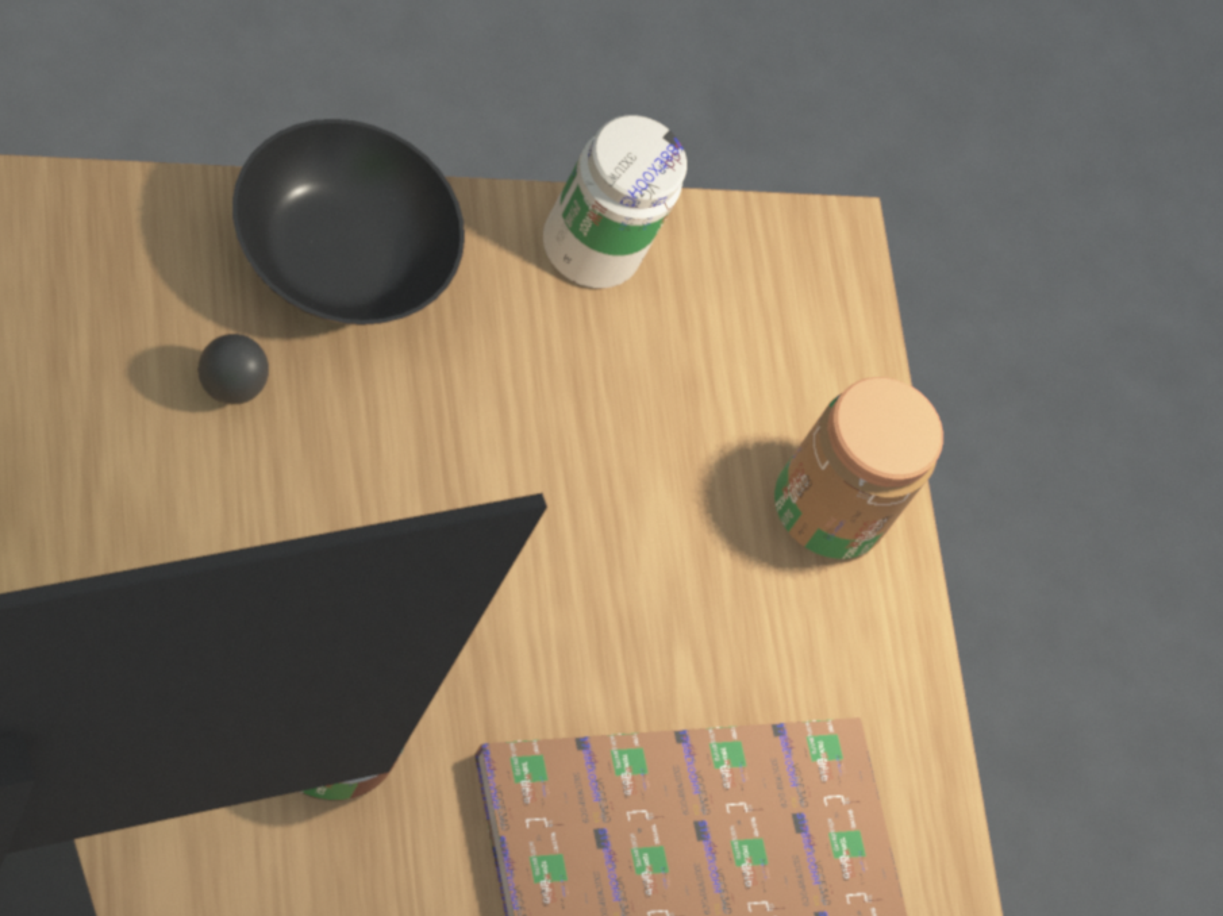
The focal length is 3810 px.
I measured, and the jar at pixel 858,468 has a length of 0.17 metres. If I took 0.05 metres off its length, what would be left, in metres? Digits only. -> 0.12
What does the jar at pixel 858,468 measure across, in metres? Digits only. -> 0.1
